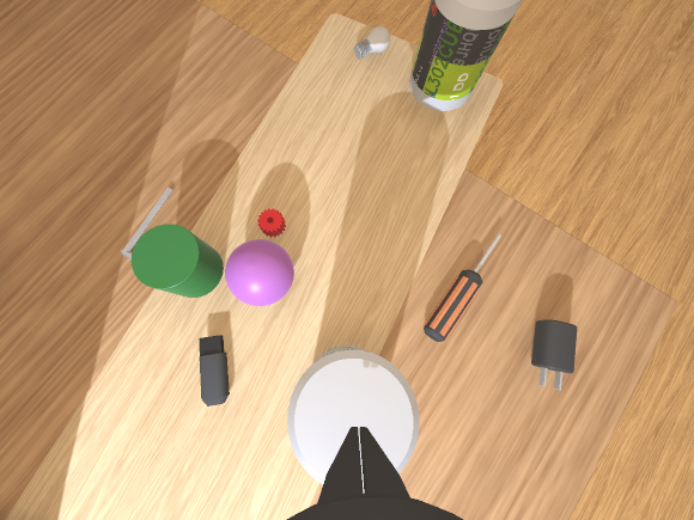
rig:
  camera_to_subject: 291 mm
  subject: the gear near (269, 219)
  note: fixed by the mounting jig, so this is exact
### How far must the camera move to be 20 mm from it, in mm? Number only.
271

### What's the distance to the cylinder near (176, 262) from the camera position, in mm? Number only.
235

